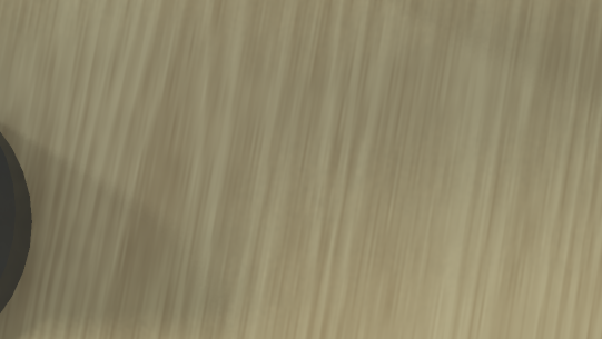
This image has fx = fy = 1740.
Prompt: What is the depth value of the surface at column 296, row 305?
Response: approx. 0.451 metres

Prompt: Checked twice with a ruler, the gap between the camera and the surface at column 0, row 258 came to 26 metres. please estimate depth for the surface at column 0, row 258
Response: That 26 metres doesn't fit this picture. I'd estimate 0.42 metres.

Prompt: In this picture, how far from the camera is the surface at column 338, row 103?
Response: approx. 0.458 metres

